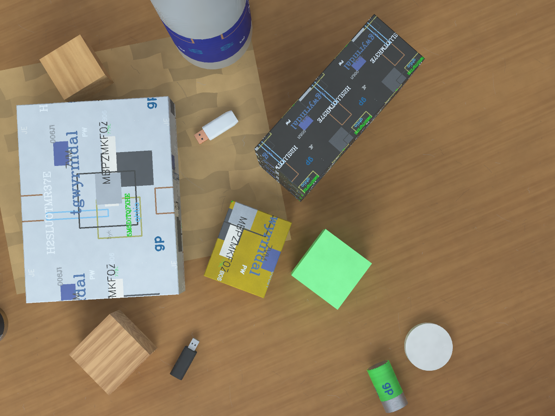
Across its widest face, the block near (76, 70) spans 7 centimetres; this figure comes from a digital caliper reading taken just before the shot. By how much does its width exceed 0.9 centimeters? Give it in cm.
6.1 centimeters.
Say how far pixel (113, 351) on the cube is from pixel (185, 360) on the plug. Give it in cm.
Roughly 11.1 centimeters.
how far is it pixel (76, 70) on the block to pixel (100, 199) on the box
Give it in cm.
Roughly 18.4 centimeters.
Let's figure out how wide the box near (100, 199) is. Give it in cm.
Roughly 21.4 centimeters.
